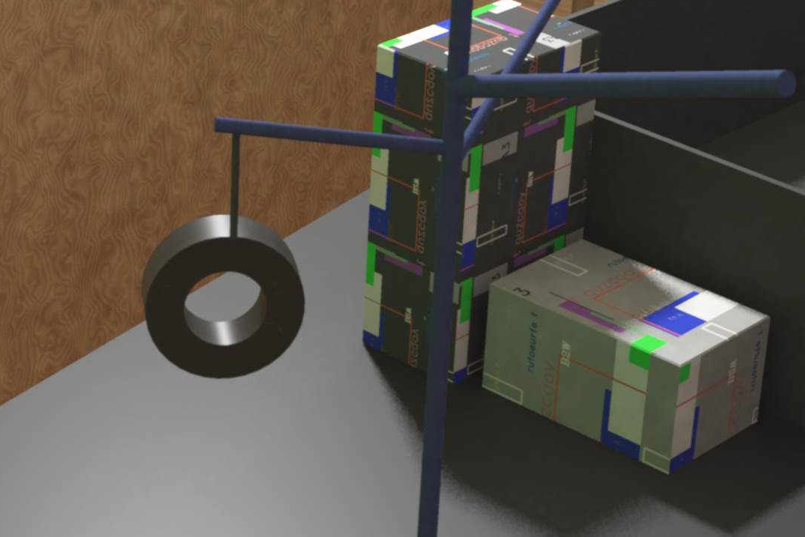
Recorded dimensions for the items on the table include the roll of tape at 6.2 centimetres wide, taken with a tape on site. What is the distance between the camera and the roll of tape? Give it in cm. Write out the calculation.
Real span = 6.2 cm (your figure)
Edge pixels: (145, 312), (300, 281)
Span in pixels = √((300 − 145)² + (312 − 281)²) = 158 px
Focal length ≈ 2570 px
Depth = focal length × real span ÷ span in pixels = 2570 × 6.2 ÷ 158 = 100.8 cm
